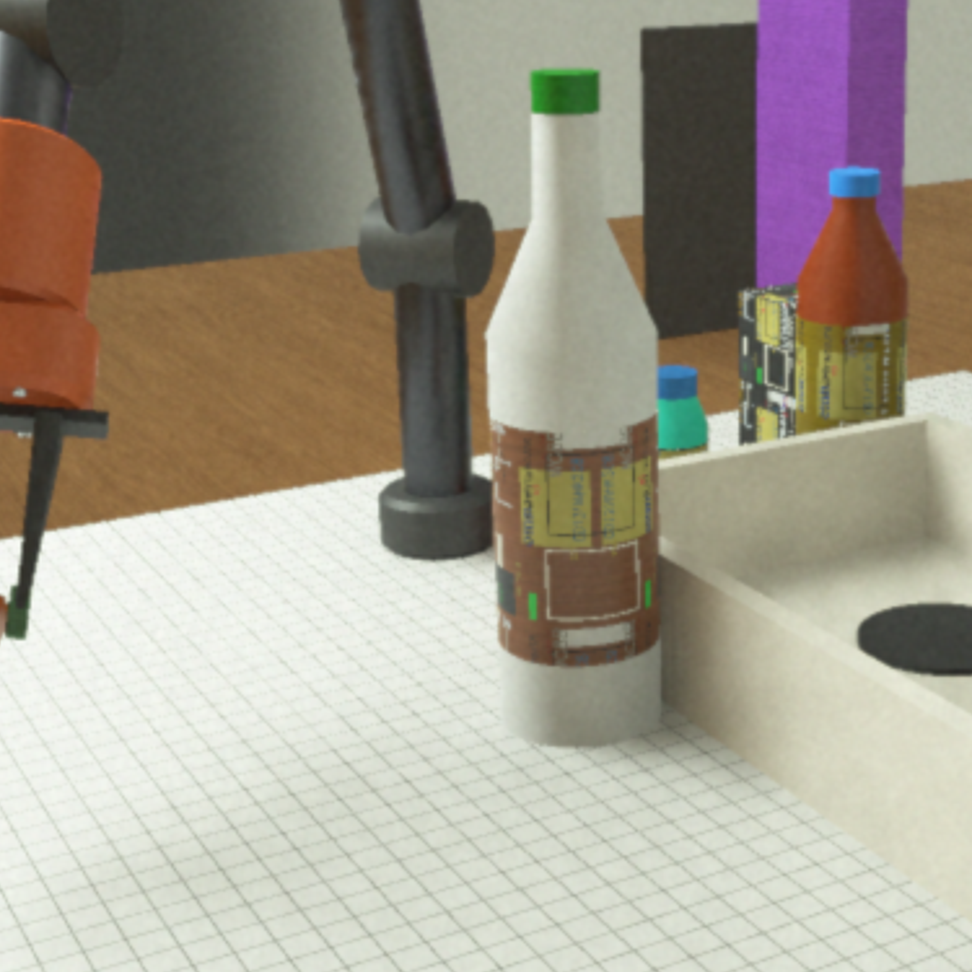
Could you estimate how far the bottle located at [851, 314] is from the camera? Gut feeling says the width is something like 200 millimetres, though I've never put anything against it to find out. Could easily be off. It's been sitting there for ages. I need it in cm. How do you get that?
Actual size ≈ 6.4 cm
Opposite edges: (797, 301), (905, 301)
Size in pixels = 905 - 797 = 108 px
Focal length ≈ 1890 px
Distance = focal length × actual size / size in pixels = 1890 × 6.4 / 108 = 112.0 cm
